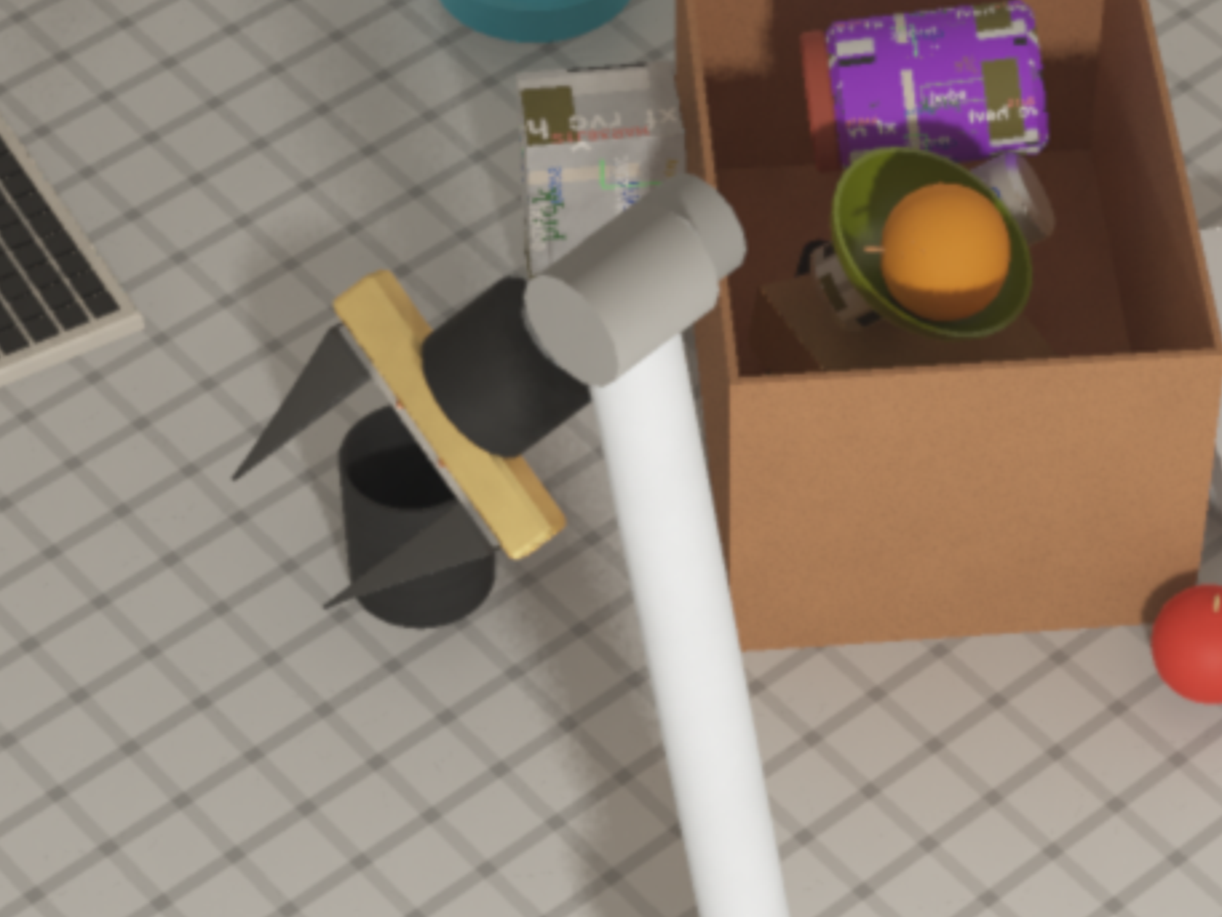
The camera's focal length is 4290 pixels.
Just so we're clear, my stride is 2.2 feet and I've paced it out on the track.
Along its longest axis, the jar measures 0.4 feet.
